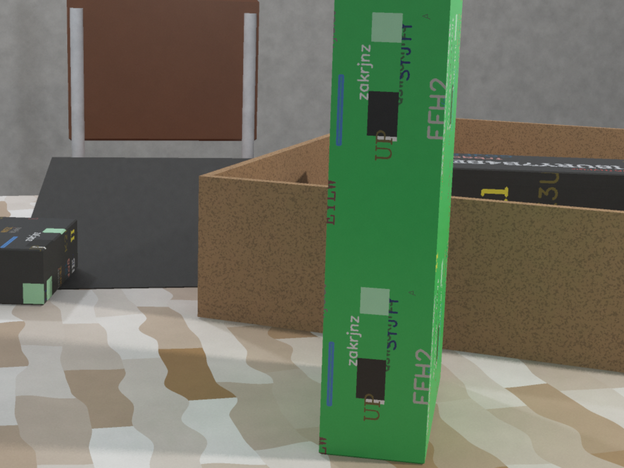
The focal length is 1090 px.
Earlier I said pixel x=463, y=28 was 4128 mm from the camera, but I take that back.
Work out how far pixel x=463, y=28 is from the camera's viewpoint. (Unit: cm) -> approximately 450.5 centimetres
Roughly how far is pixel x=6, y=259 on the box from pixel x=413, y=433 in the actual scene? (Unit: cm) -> approximately 27.7 centimetres
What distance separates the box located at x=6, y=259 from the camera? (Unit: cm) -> approximately 57.8 centimetres
